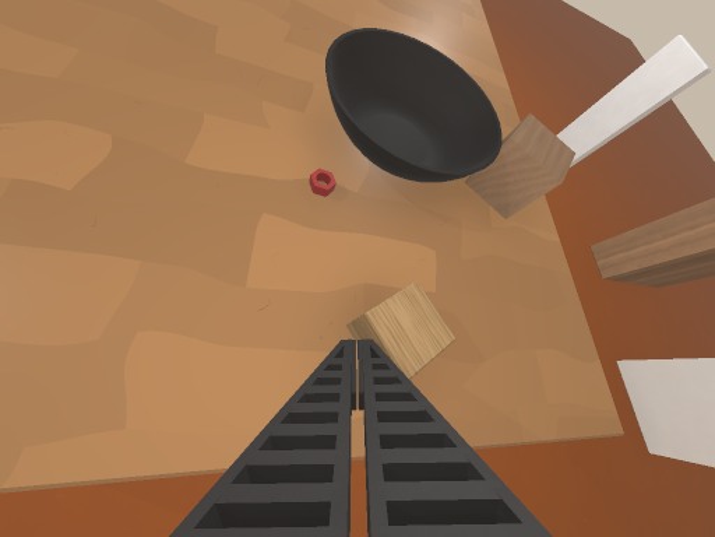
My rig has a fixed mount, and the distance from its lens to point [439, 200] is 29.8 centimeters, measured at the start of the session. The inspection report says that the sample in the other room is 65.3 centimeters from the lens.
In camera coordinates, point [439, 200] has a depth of 29.8 centimeters.
